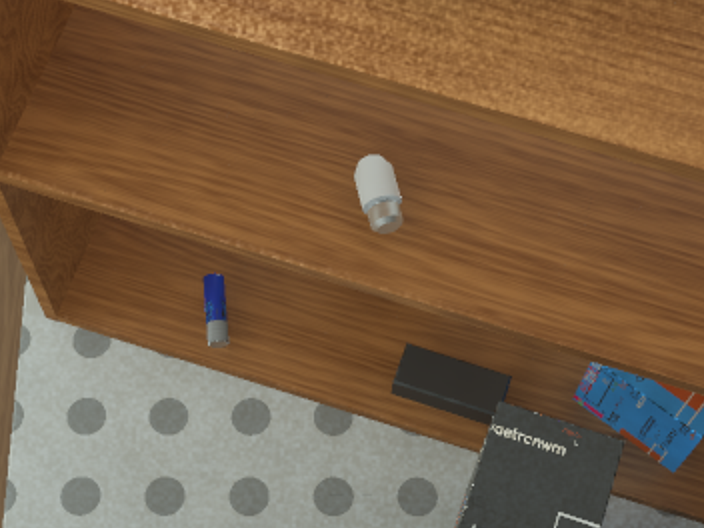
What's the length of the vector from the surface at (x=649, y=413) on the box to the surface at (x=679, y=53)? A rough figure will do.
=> 35 cm
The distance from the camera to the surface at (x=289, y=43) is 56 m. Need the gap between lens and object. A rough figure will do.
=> That 56 m doesn't fit this picture. I'd estimate 56 cm.
